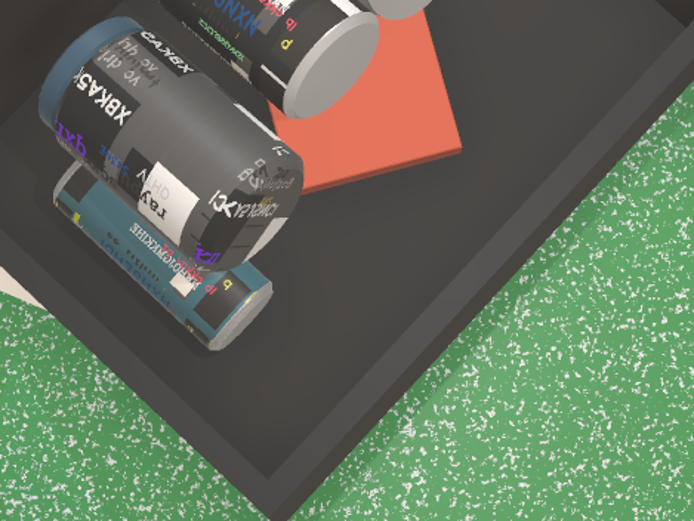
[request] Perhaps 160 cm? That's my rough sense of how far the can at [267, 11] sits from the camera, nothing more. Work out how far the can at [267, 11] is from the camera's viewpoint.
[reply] 129 cm.
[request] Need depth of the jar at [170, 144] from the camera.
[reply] 129 cm.
